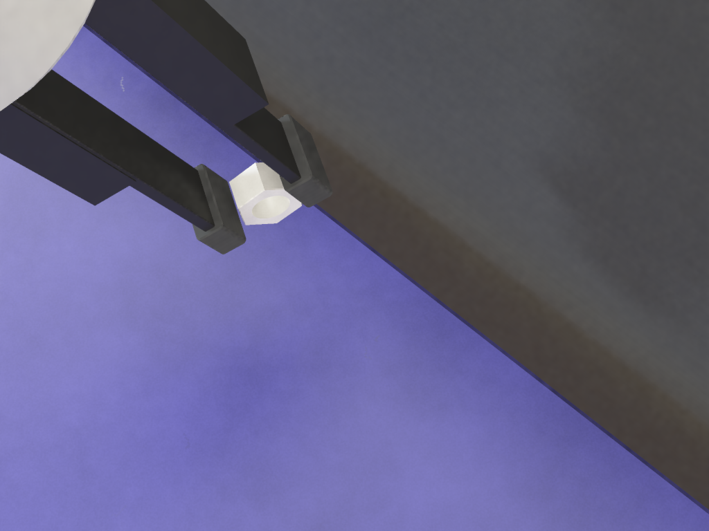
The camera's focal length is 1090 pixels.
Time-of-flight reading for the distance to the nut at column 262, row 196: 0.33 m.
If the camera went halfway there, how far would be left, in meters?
0.165 m
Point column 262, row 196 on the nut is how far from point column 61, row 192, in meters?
0.138 m
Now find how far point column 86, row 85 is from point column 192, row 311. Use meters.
0.111 m
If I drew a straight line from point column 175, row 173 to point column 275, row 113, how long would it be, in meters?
0.177 m
